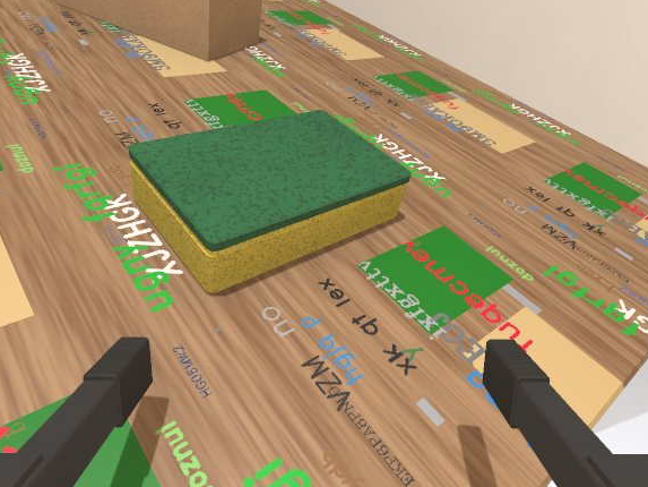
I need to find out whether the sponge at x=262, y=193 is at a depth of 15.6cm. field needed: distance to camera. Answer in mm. about 192 mm
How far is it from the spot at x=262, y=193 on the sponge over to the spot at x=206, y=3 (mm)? about 222 mm
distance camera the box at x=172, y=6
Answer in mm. about 350 mm
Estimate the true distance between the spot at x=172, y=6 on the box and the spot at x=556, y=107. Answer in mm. about 490 mm
